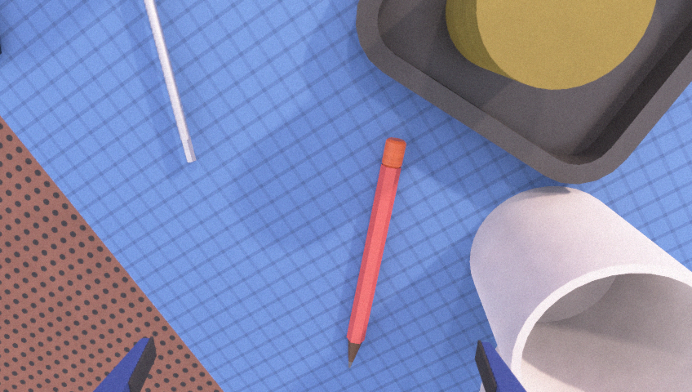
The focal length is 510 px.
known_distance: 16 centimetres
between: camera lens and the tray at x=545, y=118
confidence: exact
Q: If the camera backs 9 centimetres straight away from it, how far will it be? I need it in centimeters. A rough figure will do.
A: Going by the figure you gave, it's 25 centimetres.
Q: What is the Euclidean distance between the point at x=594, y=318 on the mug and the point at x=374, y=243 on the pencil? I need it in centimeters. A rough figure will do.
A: Straight line: 8 centimetres.
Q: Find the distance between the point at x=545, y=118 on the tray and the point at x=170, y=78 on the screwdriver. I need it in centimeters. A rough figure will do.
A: It comes to 12 centimetres.
